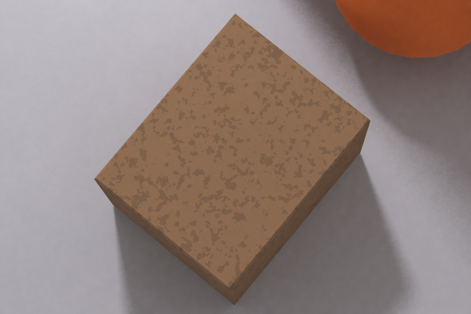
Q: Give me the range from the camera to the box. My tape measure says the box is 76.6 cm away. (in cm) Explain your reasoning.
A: Distance from the camera = 76.6 cm (given)
No estimate is needed, so the answer is 76.6 cm.
